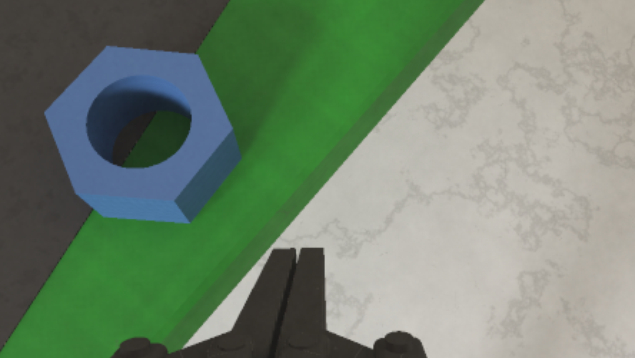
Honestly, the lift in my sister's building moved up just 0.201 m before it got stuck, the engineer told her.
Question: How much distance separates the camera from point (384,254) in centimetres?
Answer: 101.4

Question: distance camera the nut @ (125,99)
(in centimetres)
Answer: 16.7

